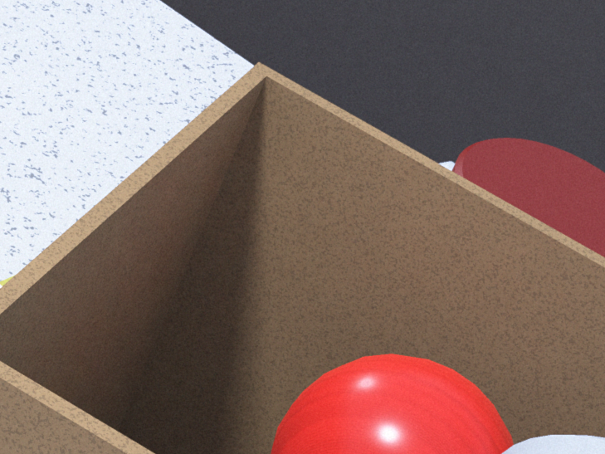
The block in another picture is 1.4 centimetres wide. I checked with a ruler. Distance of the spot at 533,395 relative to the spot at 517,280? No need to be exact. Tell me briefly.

Around 4 centimetres.

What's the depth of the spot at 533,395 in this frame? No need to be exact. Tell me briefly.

About 72 centimetres.

